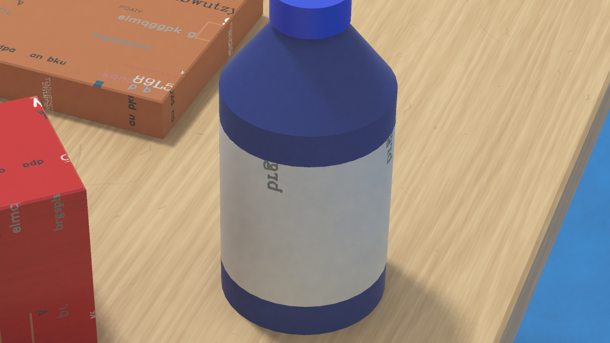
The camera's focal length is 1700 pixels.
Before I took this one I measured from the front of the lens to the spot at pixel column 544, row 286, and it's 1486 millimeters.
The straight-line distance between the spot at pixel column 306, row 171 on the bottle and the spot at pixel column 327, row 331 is 74 millimeters.
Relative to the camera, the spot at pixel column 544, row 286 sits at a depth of 1486 millimeters.
